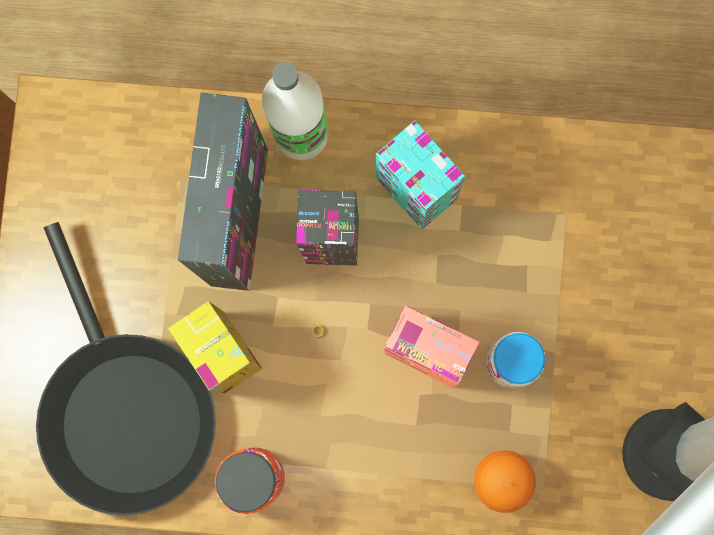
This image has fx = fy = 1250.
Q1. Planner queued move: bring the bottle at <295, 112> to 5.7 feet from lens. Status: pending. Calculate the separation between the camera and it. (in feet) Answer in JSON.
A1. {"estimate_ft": 5.1}

